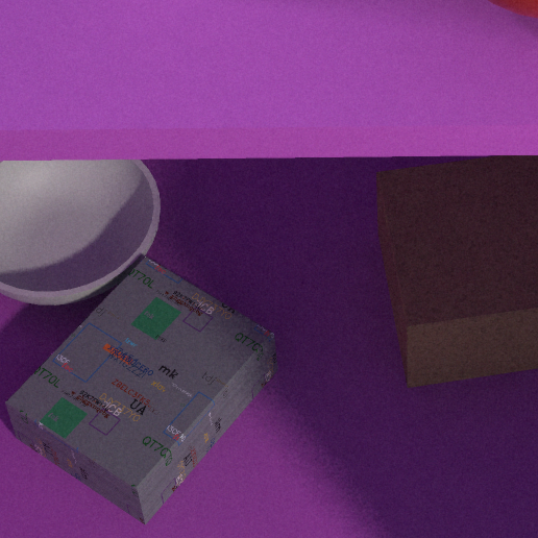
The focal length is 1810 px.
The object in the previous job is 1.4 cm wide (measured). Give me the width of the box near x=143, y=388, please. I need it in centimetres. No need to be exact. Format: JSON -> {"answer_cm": 9}
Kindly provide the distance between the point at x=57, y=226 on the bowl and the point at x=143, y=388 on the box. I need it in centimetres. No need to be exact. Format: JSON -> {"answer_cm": 12}
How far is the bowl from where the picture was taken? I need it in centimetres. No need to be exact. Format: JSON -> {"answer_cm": 84}
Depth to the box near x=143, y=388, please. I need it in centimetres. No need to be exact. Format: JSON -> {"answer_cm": 75}
